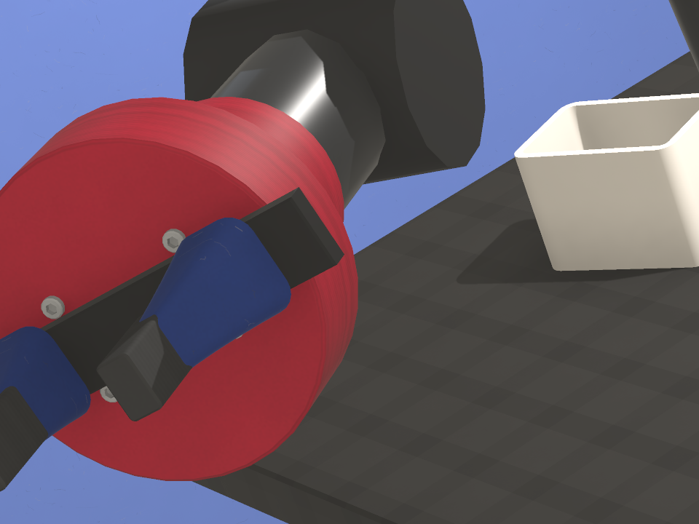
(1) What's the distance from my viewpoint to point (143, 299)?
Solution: 600 millimetres.
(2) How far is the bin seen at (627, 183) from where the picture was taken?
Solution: 1404 millimetres.
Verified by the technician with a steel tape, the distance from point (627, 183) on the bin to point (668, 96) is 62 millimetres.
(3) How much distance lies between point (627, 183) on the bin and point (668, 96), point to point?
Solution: 62 millimetres.
